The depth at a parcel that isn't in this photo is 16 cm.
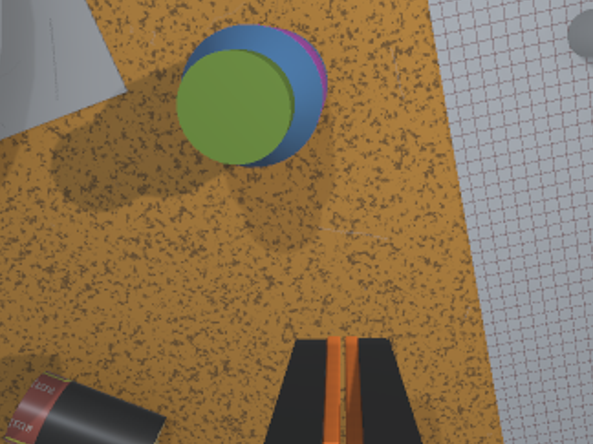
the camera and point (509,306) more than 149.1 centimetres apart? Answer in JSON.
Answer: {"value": false}
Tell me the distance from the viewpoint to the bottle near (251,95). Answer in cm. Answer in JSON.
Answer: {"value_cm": 14.6}
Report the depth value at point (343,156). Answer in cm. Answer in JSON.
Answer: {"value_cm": 24.1}
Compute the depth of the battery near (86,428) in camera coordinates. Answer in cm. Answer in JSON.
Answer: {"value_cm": 26.1}
